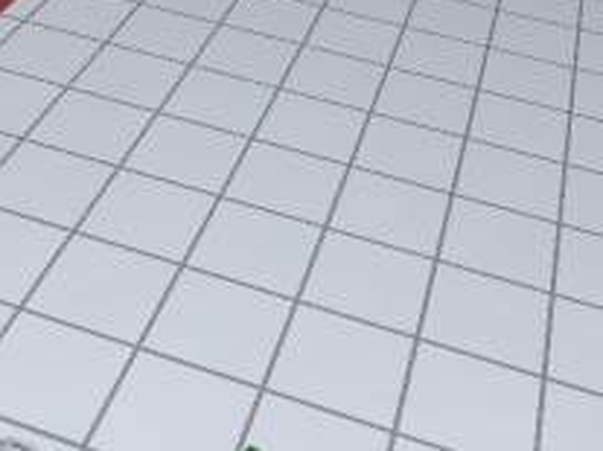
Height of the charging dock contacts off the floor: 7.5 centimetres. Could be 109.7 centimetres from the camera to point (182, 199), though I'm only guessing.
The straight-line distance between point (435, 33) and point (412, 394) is 27.3 centimetres.
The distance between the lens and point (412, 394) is 34.2 centimetres.
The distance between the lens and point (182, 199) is 40.4 centimetres.
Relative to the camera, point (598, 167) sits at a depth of 47.3 centimetres.
